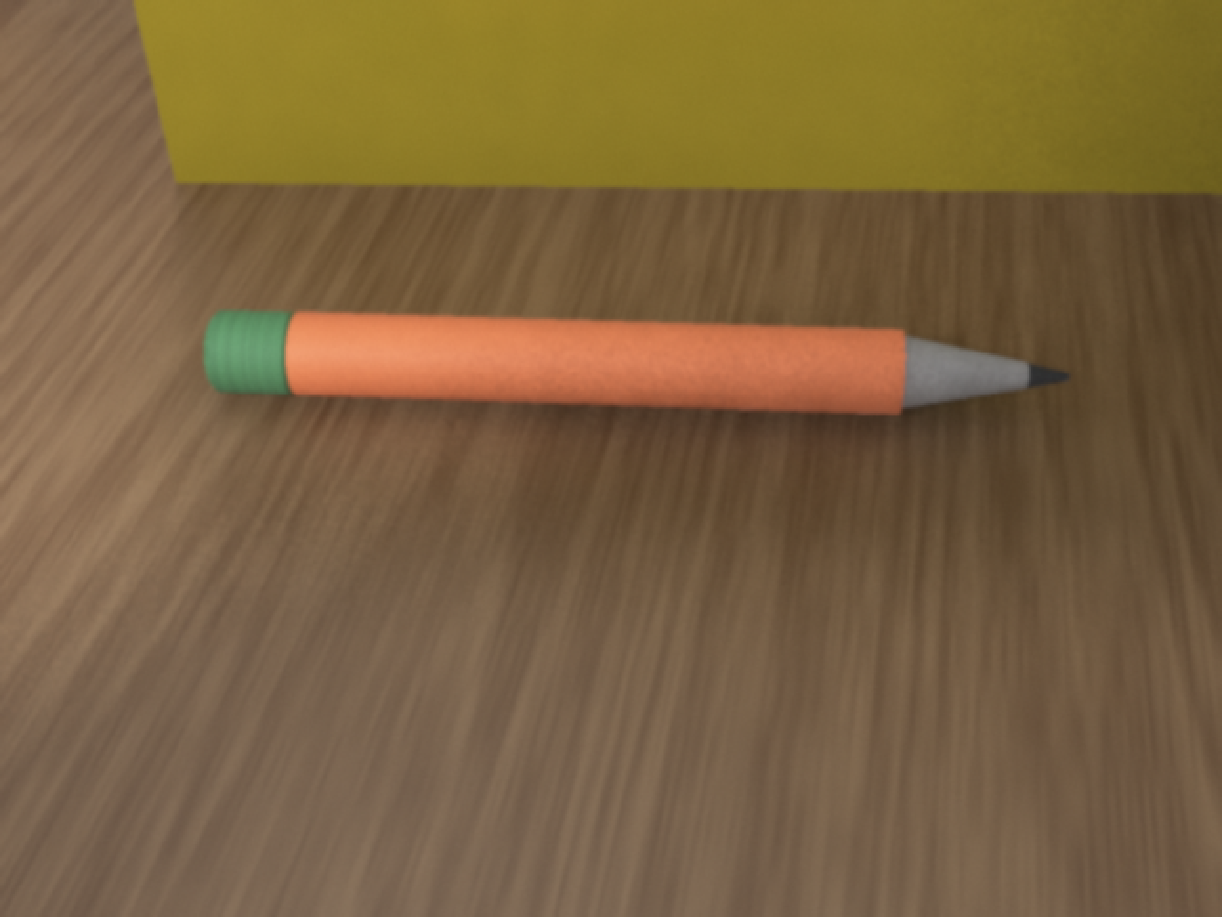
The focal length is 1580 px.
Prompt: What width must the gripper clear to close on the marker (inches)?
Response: My estimate is 0.6 in.

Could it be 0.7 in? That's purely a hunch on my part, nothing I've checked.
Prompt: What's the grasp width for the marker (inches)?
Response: Around 0.6 in across.

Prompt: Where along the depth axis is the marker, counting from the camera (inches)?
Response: 10.3 in from the camera.

